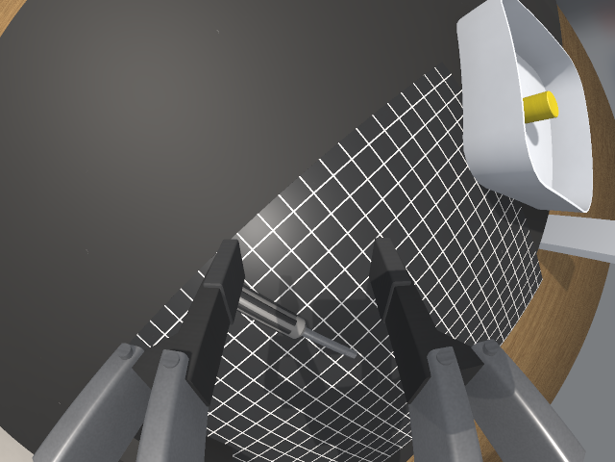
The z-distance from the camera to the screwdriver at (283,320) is 170 mm.
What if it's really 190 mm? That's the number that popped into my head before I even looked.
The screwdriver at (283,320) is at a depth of 170 mm.
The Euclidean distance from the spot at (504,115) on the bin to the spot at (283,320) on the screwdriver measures 235 mm.
